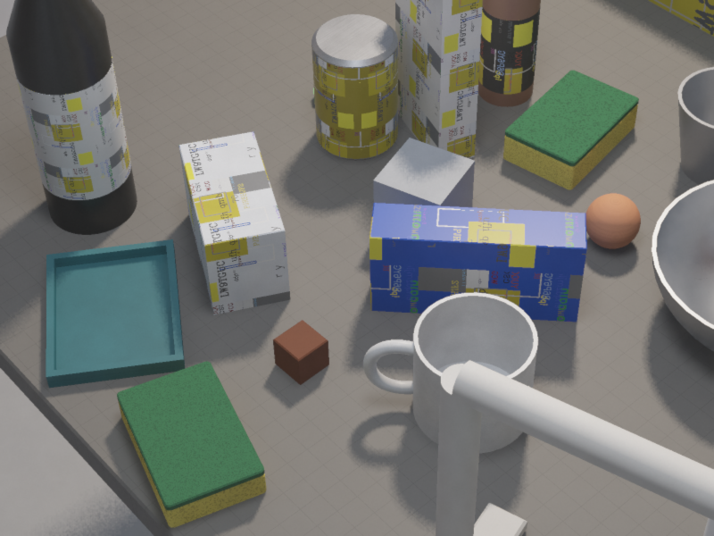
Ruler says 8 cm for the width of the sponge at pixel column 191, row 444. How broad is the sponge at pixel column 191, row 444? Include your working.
True size = 8.0 cm (from the question)
Answer: 8.0 cm
